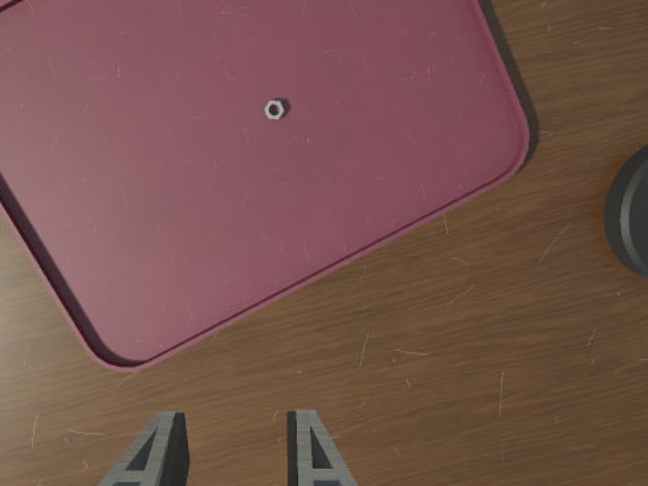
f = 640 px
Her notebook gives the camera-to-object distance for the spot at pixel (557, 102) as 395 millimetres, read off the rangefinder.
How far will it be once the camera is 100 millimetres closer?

295 millimetres.

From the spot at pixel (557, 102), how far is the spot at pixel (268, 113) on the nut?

172 millimetres.

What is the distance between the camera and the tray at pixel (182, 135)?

361 millimetres.

